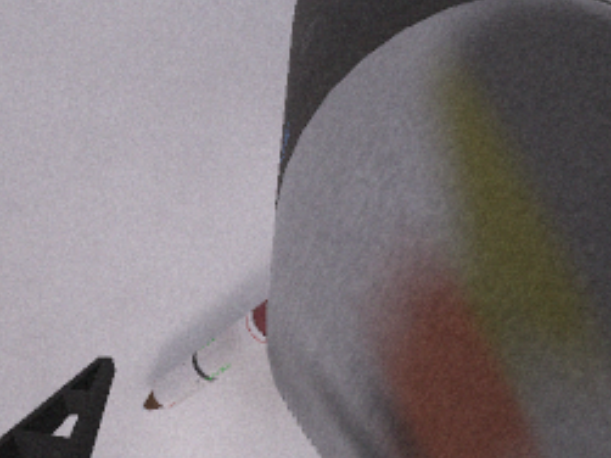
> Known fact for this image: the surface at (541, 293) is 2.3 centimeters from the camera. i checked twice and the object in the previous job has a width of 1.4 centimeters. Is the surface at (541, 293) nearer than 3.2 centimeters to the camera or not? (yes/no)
yes
